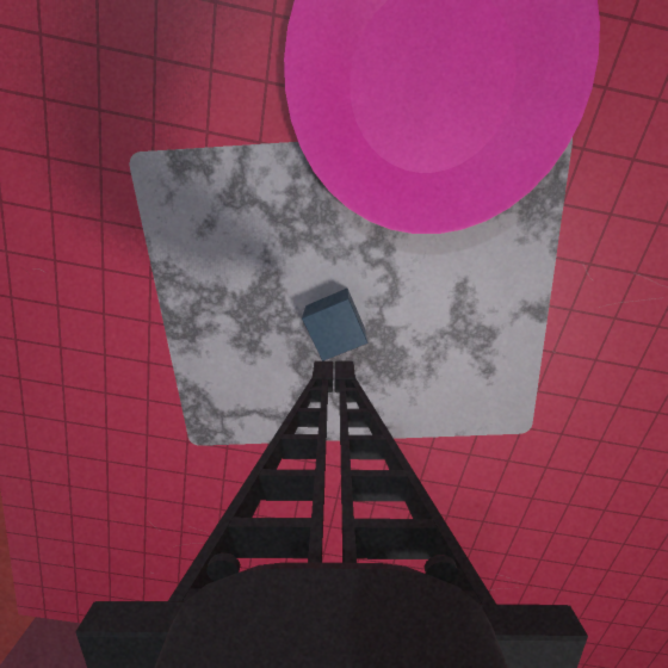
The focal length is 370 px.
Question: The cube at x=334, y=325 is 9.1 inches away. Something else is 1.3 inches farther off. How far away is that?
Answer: It works out to 10.4 inches.

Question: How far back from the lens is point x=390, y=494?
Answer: 3.4 inches from the camera.

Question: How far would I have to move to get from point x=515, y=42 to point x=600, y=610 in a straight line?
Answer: 19 inches

